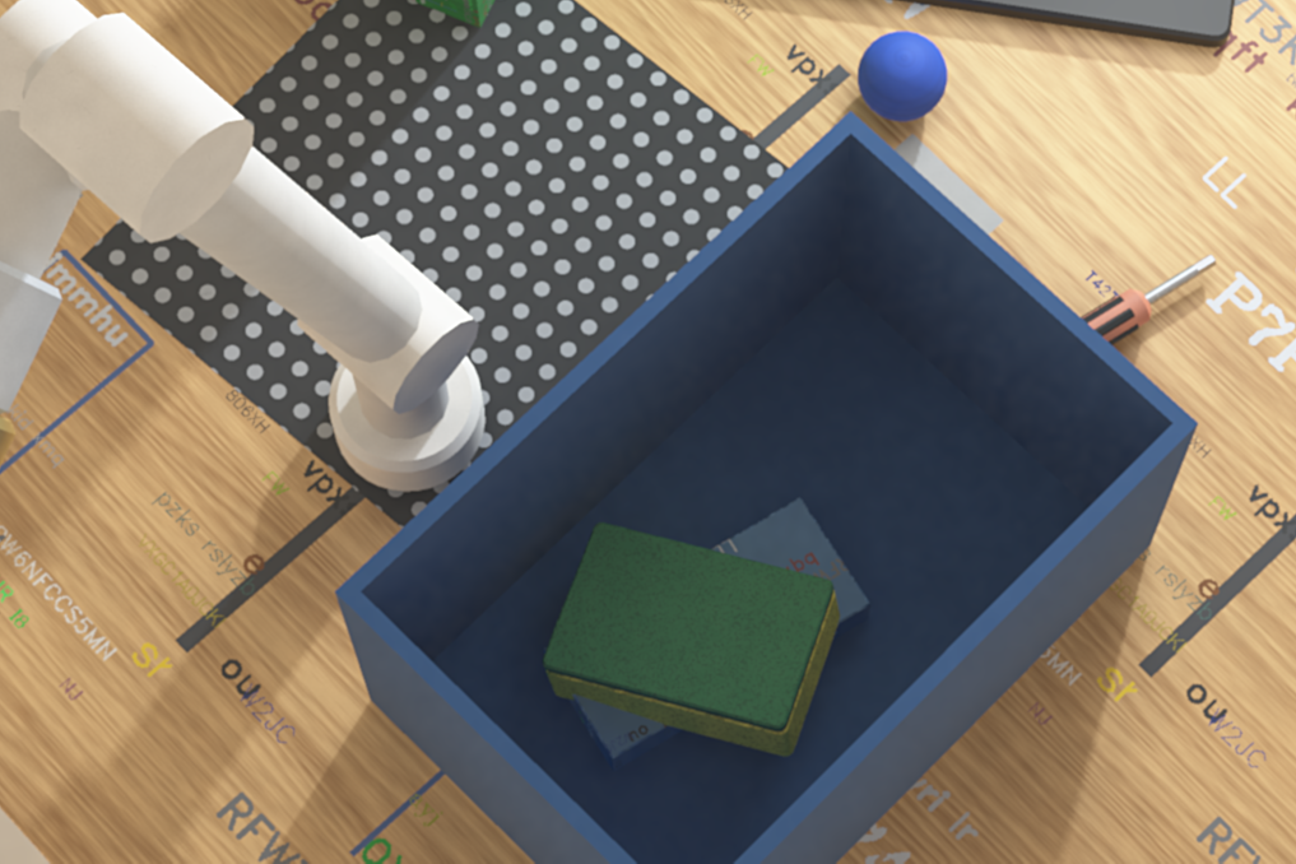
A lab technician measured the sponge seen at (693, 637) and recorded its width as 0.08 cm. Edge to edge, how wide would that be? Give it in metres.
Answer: Roughly 0.08 m. The 0.08 cm figure must have the wrong number or unit.
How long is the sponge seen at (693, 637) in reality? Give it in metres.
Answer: 0.12 m
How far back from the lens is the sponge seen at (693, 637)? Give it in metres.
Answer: 1.57 m
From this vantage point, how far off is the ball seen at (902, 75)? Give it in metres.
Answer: 1.69 m
